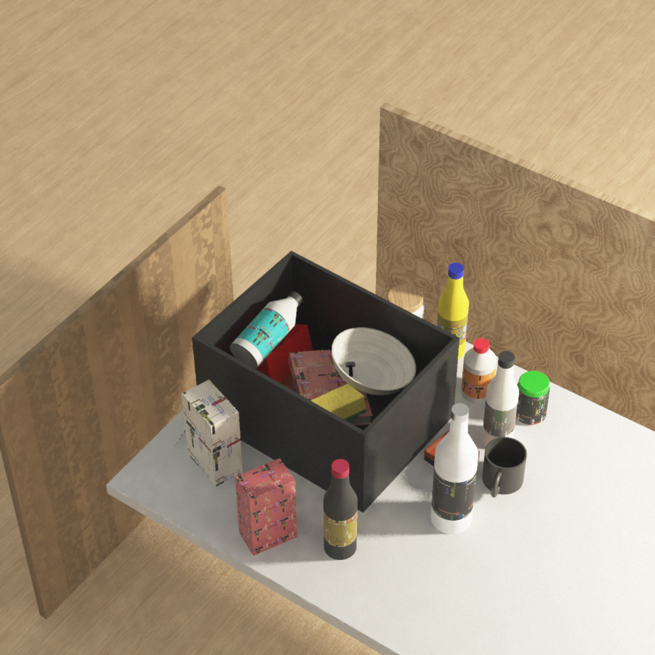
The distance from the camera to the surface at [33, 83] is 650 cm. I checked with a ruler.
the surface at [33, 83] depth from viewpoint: 650 cm.
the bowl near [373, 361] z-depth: 396 cm.
